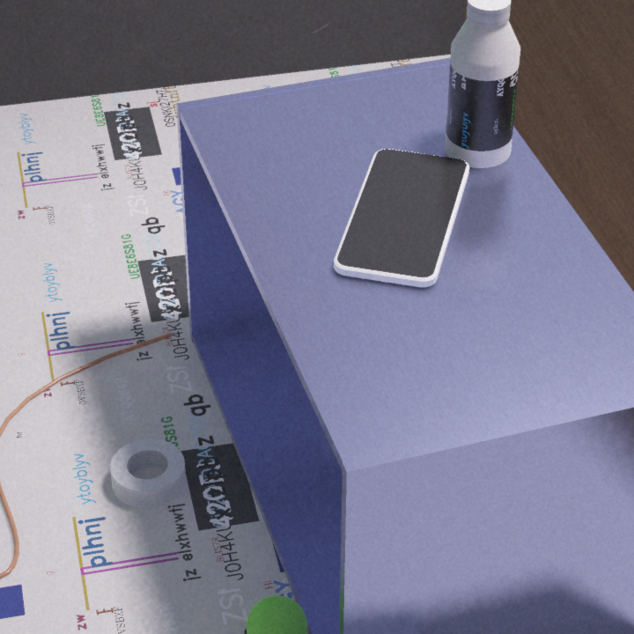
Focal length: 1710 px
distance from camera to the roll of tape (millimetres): 1306
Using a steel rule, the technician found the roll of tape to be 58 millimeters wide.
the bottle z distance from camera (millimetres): 1236
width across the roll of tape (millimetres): 58
